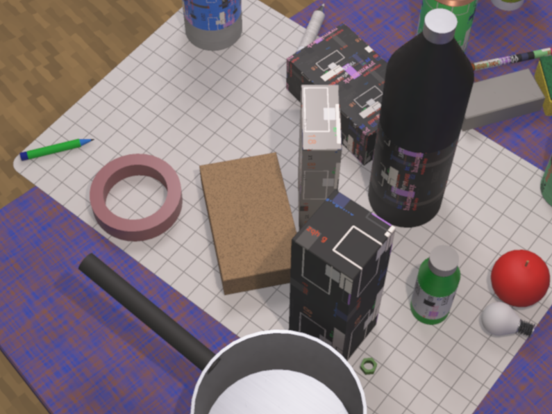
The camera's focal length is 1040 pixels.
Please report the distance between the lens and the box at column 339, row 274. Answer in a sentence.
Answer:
It's roughly 94.9 centimeters from the lens.
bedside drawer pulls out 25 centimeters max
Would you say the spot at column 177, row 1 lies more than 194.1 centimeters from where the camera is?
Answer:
Yep
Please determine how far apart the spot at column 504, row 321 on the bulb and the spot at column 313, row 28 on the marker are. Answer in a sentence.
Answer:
The distance is about 46.9 centimeters.
